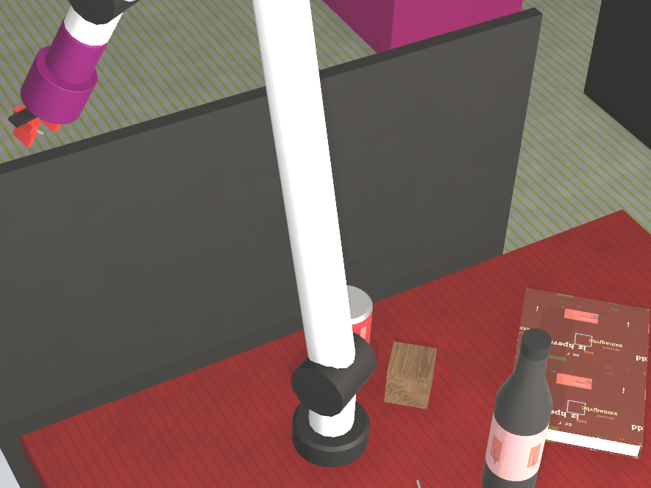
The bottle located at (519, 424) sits 1.4 m from the camera.
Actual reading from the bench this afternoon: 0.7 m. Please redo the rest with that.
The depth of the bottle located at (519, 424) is 0.7 m.
